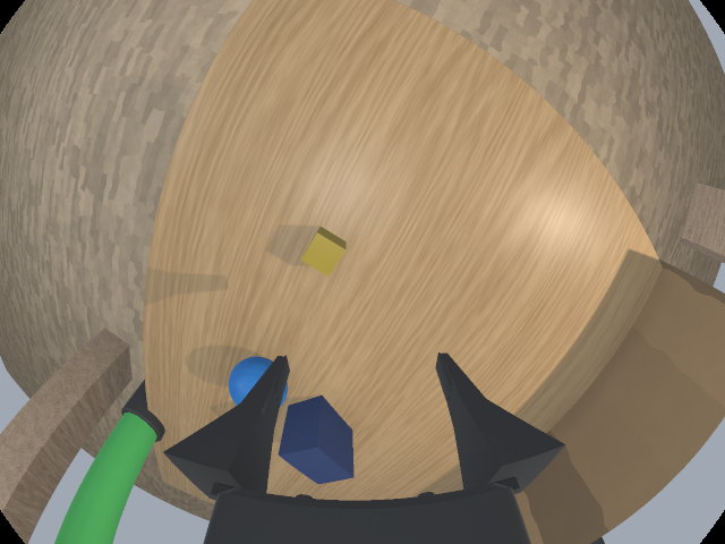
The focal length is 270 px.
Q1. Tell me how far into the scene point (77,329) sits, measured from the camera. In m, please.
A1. Approximately 1.027 m

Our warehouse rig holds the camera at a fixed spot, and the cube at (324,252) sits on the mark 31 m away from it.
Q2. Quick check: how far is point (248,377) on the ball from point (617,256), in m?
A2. Approximately 0.476 m

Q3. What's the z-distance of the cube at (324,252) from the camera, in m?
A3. That 31 m doesn't fit this picture. I'd estimate 0.208 m.

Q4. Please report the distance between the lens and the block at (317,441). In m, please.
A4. Approximately 0.232 m

